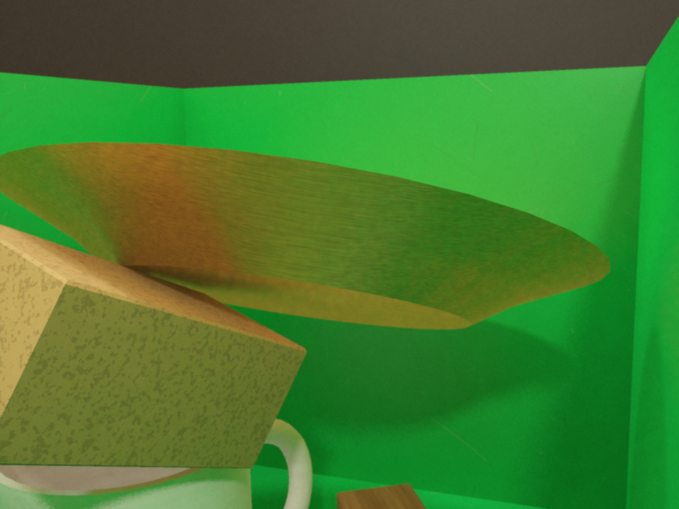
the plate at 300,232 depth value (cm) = 18.2
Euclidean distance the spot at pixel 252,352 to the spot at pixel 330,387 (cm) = 19.6
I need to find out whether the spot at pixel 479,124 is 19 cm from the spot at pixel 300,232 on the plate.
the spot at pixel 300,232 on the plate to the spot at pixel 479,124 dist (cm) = 19.3
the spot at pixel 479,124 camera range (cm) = 34.9
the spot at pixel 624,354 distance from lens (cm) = 34.3
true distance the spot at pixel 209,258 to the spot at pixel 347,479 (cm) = 24.6
